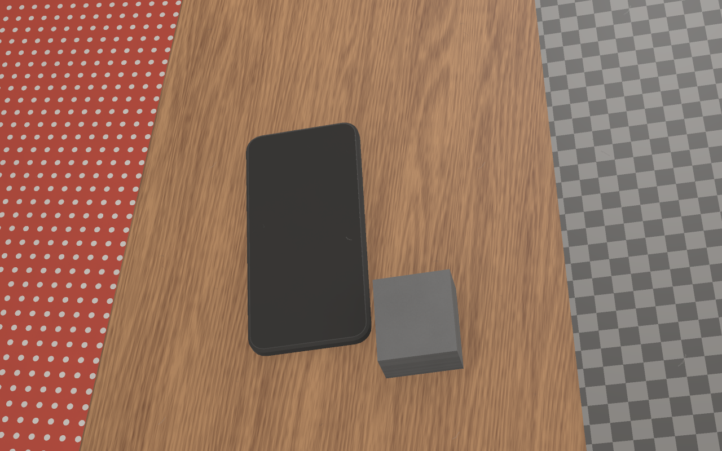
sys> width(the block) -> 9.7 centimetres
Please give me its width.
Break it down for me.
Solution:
True size = 9.7 cm, as given
There's nothing to calculate: the width is 9.7 cm.
